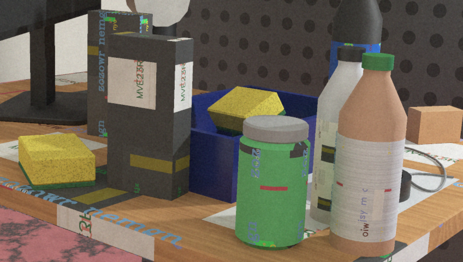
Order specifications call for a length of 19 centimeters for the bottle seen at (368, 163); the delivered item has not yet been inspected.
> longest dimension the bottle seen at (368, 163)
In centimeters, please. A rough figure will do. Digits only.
20
